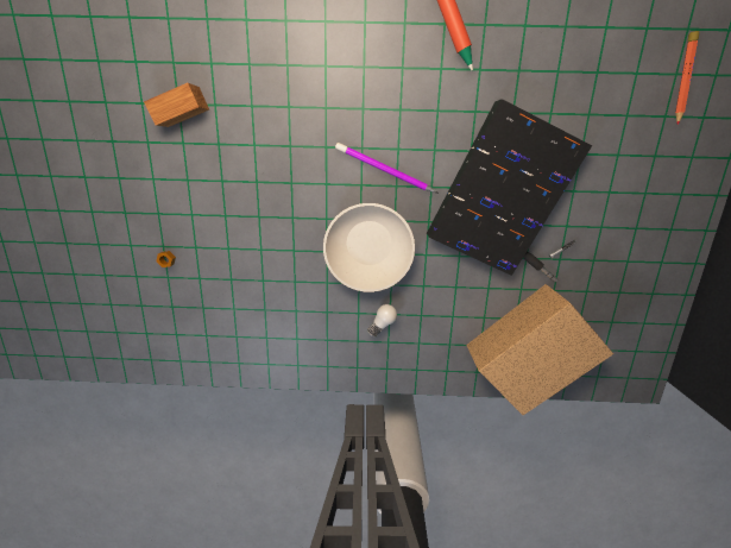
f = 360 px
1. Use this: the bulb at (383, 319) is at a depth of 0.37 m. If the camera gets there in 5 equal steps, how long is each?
0.074 m
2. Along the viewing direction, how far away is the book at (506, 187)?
0.326 m
